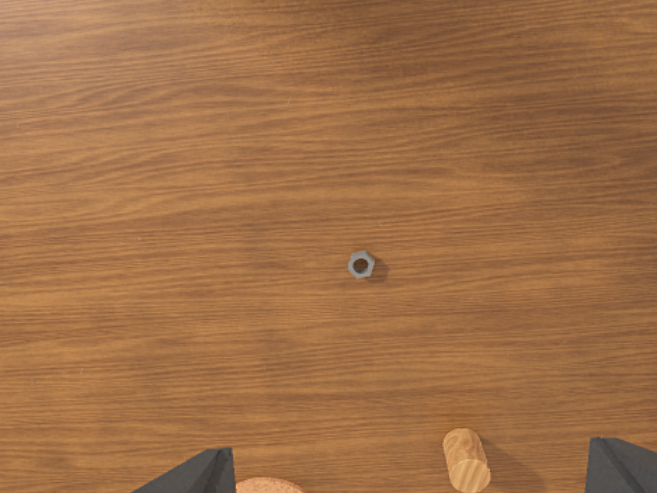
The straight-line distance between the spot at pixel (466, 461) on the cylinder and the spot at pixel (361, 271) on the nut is 14.8 cm.
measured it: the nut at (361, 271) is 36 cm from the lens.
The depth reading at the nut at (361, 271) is 36 cm.
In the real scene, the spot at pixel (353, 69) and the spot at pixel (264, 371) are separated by 22.1 cm, point to point.
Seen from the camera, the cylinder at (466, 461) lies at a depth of 35.2 cm.
